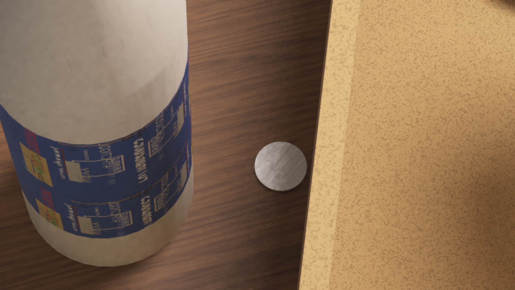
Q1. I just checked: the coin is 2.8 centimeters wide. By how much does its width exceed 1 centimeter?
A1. That would be 1.8 centimeters.

